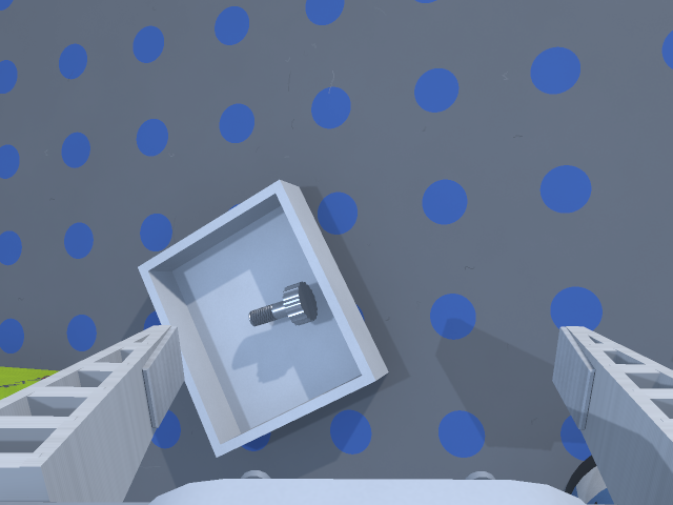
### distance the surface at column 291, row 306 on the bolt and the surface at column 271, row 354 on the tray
0.036 m.

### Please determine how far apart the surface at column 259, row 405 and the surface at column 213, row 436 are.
0.026 m.

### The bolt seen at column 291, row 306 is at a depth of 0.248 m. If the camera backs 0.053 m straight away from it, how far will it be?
0.301 m.

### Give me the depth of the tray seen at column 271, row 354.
0.271 m.

